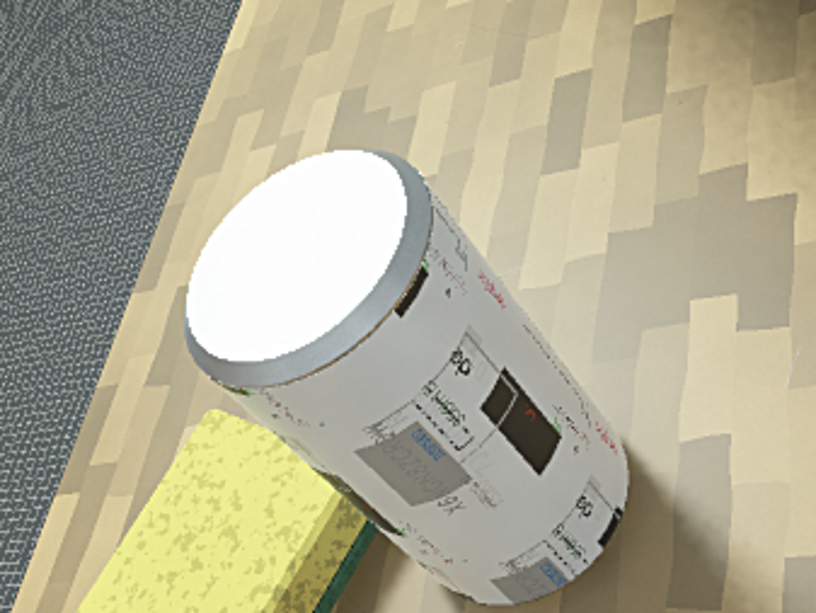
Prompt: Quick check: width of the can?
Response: ~0.061 metres

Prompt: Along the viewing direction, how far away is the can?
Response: ~0.26 metres

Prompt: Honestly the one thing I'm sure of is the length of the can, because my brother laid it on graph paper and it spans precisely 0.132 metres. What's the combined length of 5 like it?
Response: 0.66 metres

